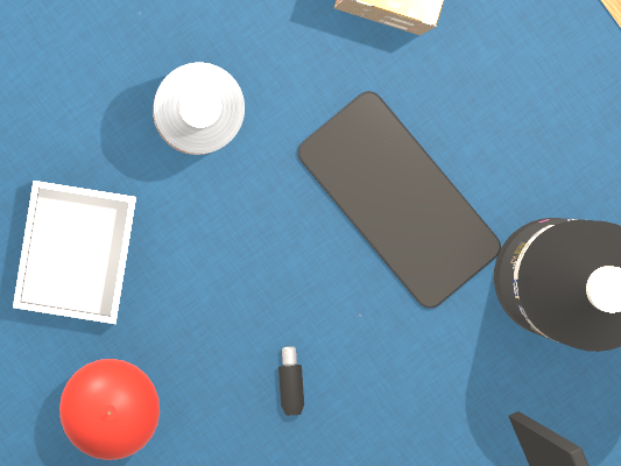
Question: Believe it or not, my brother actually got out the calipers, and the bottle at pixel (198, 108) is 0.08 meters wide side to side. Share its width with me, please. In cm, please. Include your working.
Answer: Actual size ≈ 8.0 cm, as given
No estimate is needed, so the answer is 8.0 cm.
